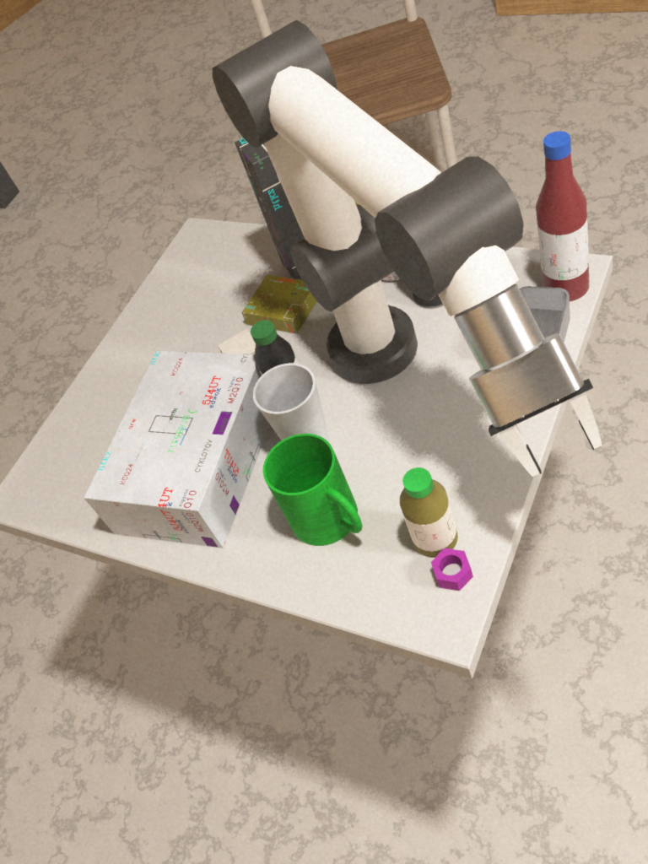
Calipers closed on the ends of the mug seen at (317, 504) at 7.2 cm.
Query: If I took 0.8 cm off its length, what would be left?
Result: 6.4 cm.
